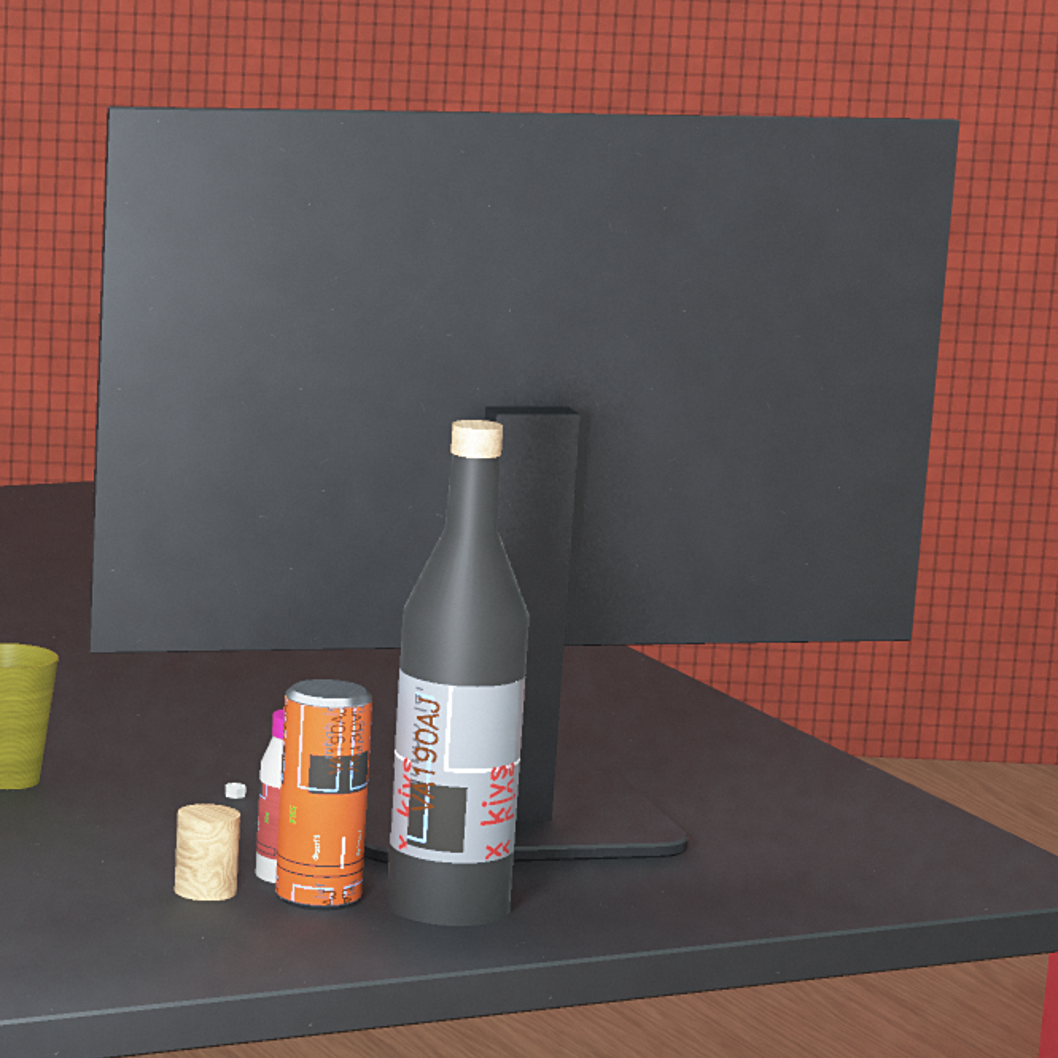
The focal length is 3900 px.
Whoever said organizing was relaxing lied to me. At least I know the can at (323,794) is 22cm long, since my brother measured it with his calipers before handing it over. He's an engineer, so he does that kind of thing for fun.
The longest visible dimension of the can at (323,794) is 22cm.
